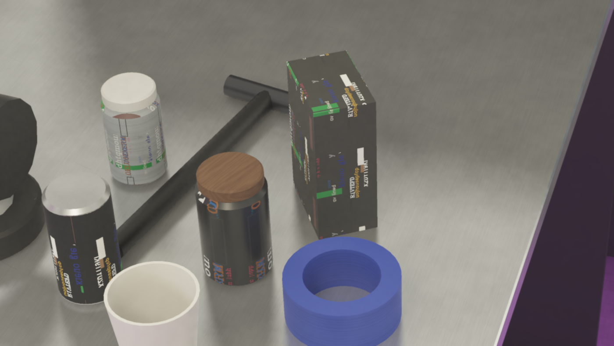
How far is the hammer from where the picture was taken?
1.63 meters or so.
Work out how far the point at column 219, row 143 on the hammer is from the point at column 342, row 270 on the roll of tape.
Around 0.25 meters.
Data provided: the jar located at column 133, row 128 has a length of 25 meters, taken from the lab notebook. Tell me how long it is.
I think there's been a mix-up: it looks like 0.12 meters, not 25 meters.
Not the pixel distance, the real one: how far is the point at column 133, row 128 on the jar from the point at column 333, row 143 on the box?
It's about 0.23 meters.
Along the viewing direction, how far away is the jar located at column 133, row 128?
The camera is 1.56 meters from the jar located at column 133, row 128.
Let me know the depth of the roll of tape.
Estimated at 1.46 meters.
